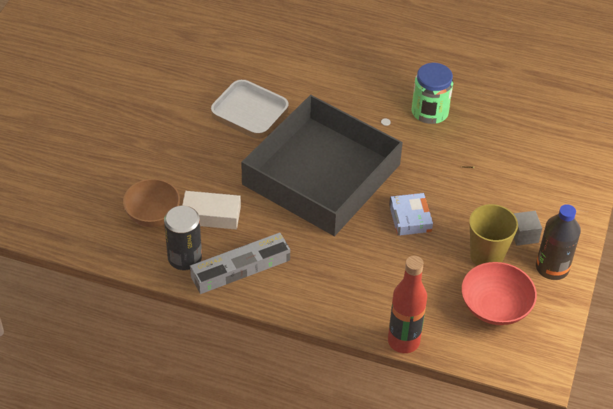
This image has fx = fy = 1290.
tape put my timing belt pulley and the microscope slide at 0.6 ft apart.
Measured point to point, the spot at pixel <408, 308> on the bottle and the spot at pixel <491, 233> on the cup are 1.1 ft apart.
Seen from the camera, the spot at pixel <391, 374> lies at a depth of 10.9 ft.
